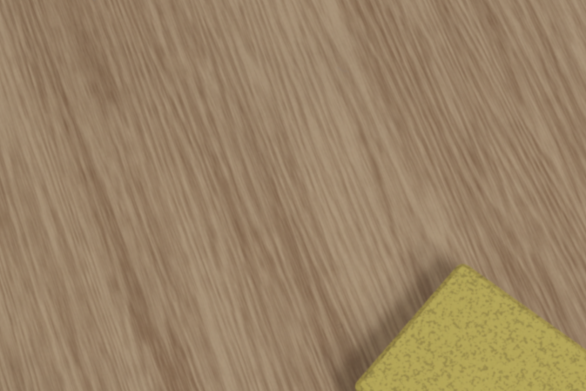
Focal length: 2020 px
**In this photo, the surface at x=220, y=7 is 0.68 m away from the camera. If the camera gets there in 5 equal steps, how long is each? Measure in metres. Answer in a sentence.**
That would be 0.136 m.

